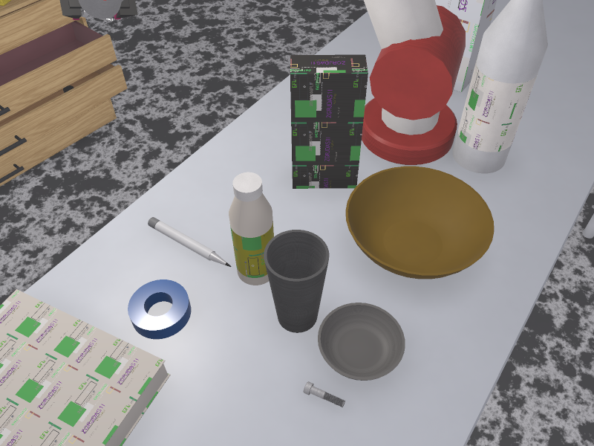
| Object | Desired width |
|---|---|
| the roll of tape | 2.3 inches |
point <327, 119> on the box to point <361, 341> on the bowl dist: 10.6 inches
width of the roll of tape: 2.6 inches
